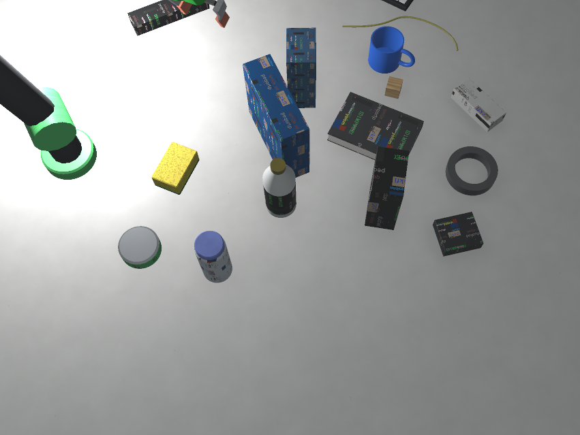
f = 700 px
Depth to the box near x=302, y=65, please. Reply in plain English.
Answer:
Approximately 1.45 m.
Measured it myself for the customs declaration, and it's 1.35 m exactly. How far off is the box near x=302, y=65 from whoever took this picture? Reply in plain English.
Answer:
The depth is 1.35 m.
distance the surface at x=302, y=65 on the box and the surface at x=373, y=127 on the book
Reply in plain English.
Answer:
Straight line: 0.2 m.
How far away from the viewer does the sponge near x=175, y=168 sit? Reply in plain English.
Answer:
Depth: 1.39 m.
